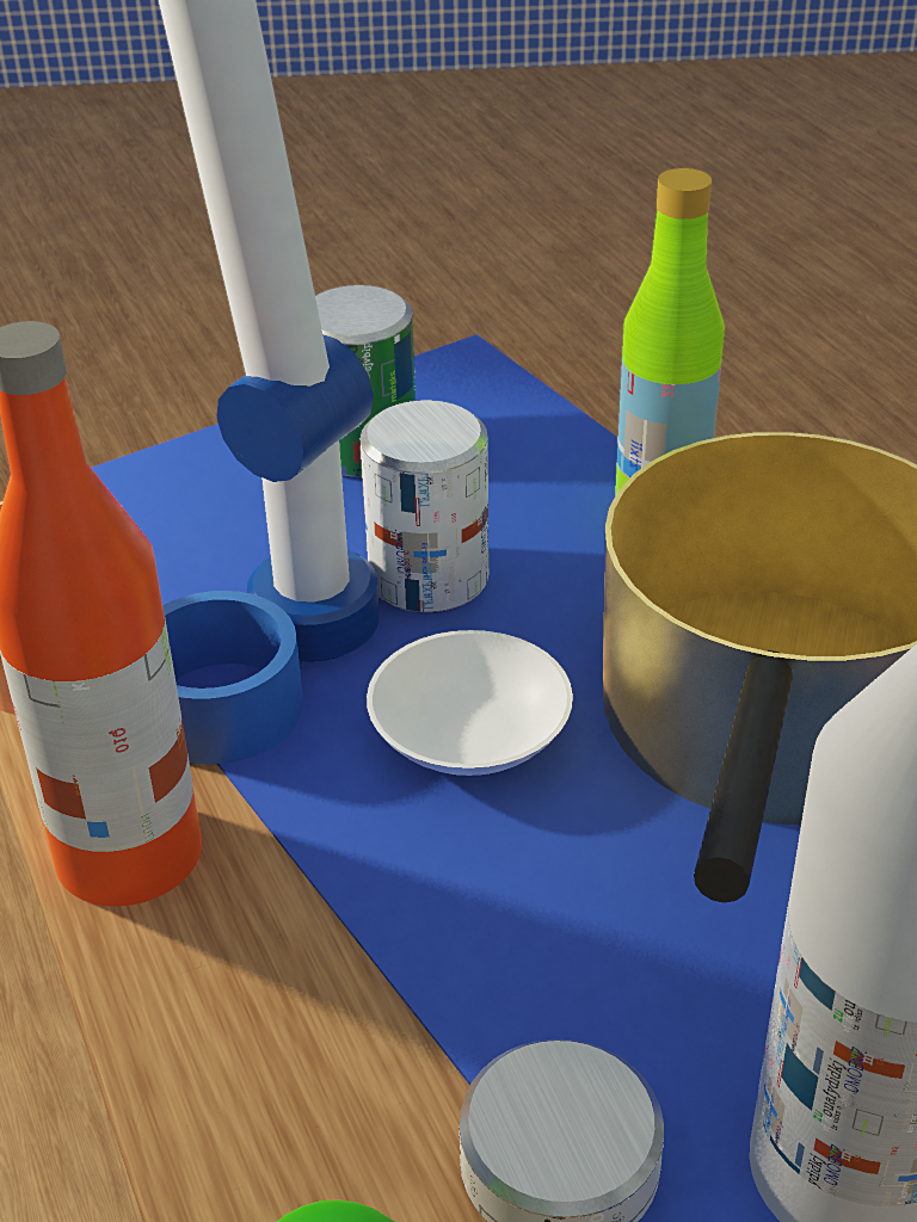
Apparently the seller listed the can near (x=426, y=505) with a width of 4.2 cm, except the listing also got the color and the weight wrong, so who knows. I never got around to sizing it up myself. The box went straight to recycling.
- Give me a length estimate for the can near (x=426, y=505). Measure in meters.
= 0.126
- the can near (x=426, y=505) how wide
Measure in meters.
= 0.072
